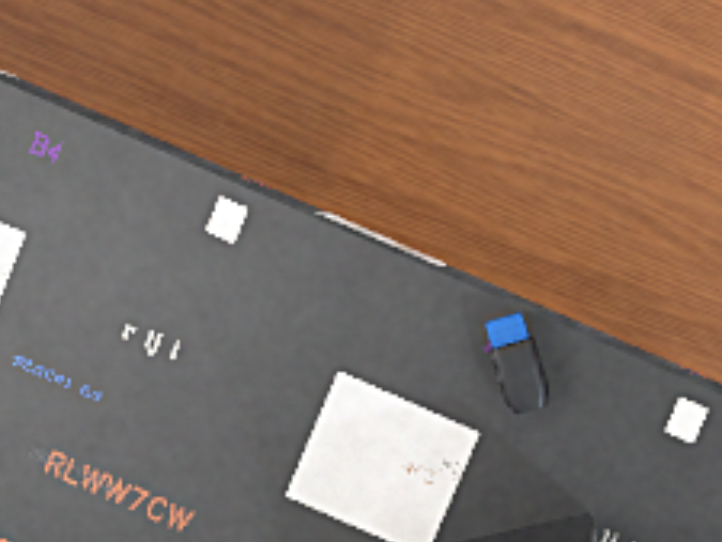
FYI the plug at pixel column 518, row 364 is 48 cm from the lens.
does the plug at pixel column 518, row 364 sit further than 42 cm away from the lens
Yes.

